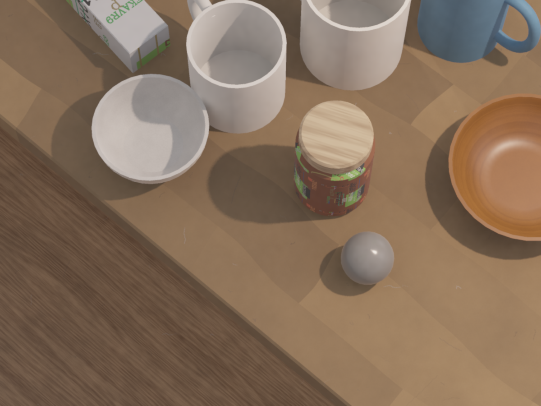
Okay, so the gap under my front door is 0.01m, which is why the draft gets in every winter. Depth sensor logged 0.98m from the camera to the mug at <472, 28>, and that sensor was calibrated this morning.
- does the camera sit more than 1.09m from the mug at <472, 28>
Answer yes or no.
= No.
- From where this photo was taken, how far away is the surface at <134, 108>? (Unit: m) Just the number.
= 1
